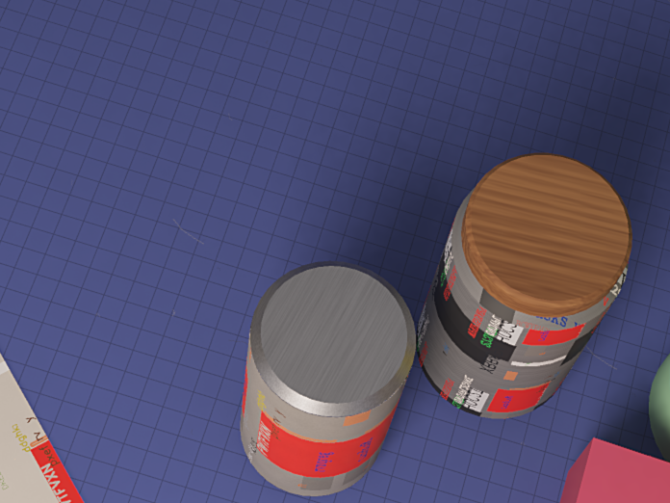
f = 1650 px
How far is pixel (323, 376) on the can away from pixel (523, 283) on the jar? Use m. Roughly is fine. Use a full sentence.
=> A straight line from pixel (323, 376) on the can to pixel (523, 283) on the jar would be 0.09 meters long.
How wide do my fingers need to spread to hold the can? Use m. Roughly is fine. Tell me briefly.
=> In reality, the can is 0.06 meters wide.
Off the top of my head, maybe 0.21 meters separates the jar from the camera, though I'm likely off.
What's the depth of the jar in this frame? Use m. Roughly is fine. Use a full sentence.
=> Seen from the camera, the jar lies at a depth of 0.65 meters.
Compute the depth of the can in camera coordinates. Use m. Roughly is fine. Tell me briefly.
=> The can sits 0.64 meters from the camera.
